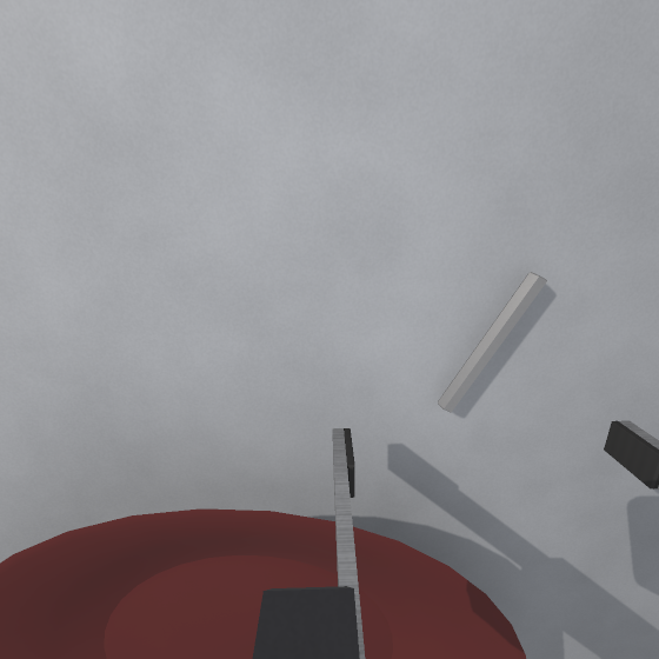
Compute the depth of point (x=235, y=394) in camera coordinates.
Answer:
10.6 centimeters
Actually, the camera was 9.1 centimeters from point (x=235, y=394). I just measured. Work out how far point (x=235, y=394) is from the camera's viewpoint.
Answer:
9.1 centimeters
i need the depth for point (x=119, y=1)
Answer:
6.2 centimeters
